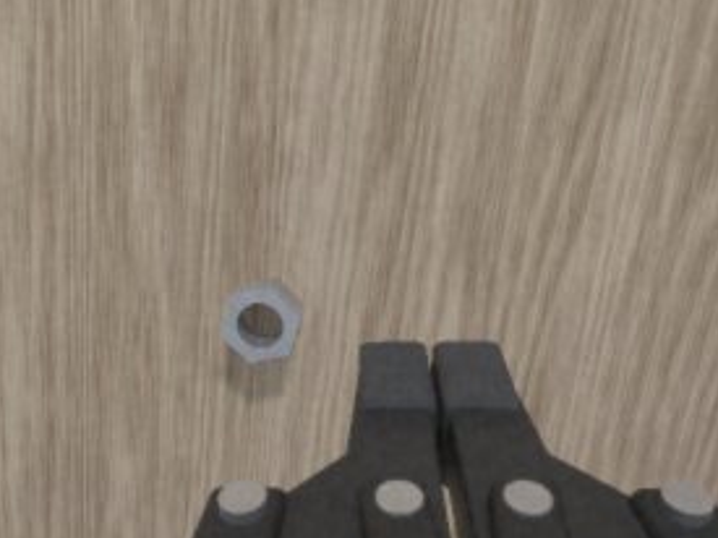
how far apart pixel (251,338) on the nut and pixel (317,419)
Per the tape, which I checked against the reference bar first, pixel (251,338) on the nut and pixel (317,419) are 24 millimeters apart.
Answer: 24 millimeters.
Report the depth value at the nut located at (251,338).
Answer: 142 millimeters.
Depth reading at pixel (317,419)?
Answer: 150 millimeters.
